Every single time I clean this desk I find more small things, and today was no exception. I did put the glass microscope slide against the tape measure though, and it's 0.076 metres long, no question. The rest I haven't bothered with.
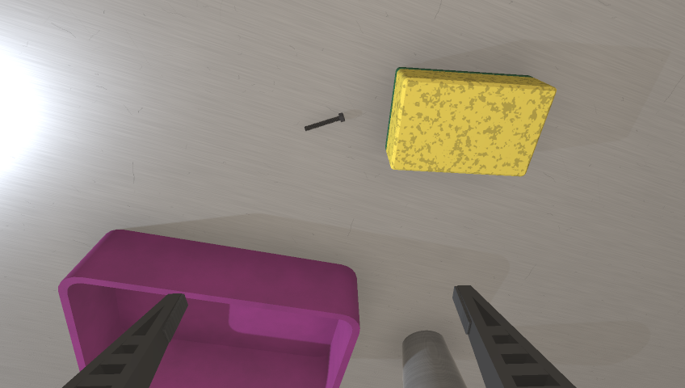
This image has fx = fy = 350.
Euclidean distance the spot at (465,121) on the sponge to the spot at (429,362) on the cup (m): 0.25
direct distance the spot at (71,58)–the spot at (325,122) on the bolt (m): 0.18
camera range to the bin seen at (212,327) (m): 0.38
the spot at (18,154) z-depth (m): 0.28
